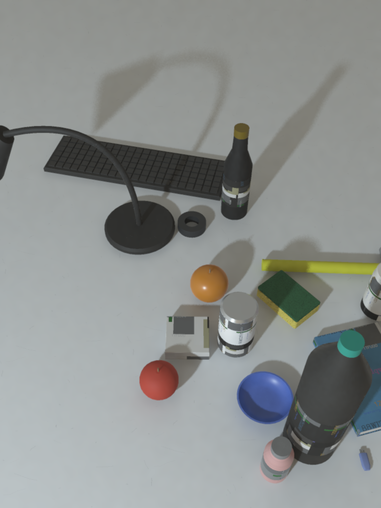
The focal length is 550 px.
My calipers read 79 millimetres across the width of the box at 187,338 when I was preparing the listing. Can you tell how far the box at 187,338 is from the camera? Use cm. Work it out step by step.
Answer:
Physical size = 7.9 cm, as given
Edges: (166, 337), (209, 338)
Size in pixels = √((209 − 166)² + (338 − 337)²) = 43 px
Depth = focal length × physical size ÷ size in pixels = 550 × 7.9 ÷ 43 = 101.0 cm
